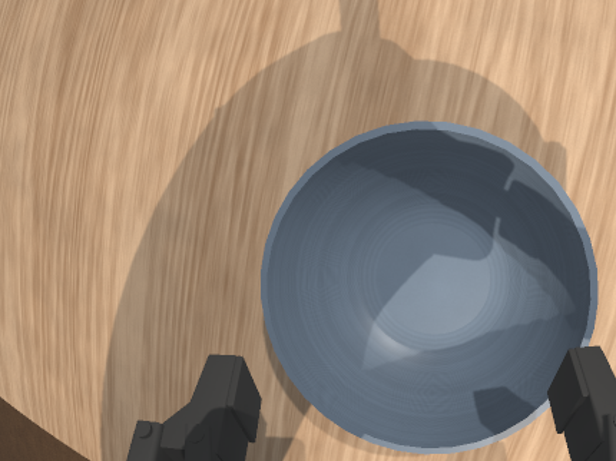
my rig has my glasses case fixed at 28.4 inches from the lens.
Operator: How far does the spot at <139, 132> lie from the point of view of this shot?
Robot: 10.1 inches.
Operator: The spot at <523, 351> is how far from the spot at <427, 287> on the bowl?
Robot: 2.1 inches.
